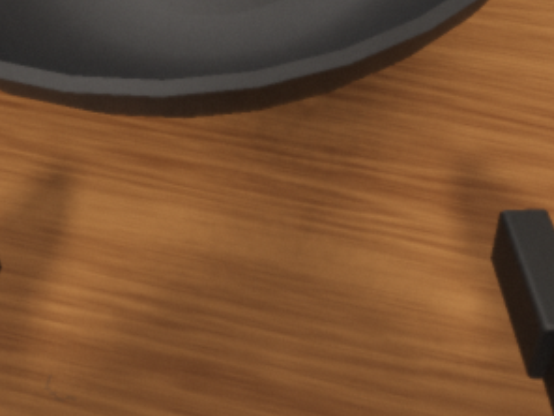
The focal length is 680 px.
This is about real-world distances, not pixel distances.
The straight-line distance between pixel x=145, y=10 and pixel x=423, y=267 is 9.2 cm.
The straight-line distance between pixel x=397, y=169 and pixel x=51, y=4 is 9.4 cm.
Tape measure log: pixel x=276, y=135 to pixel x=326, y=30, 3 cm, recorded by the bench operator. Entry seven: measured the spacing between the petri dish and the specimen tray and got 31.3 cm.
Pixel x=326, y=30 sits 17 cm from the camera.
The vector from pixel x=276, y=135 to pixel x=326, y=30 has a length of 3 cm.
